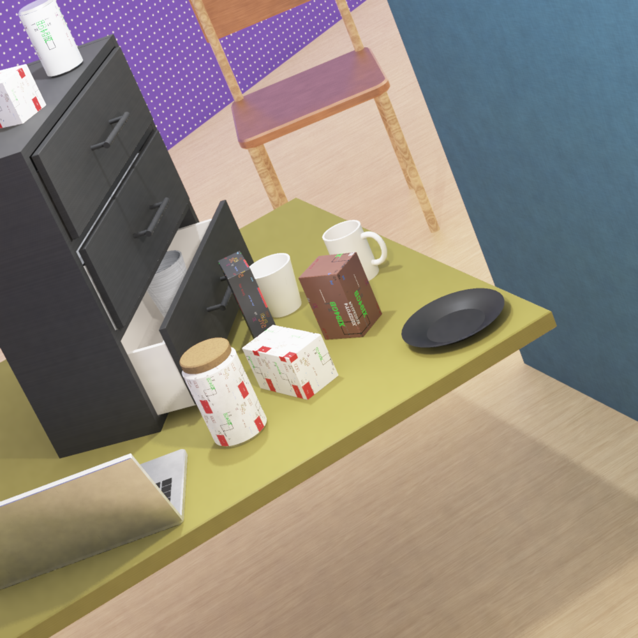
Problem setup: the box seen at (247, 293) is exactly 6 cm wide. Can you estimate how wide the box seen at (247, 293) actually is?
6 cm
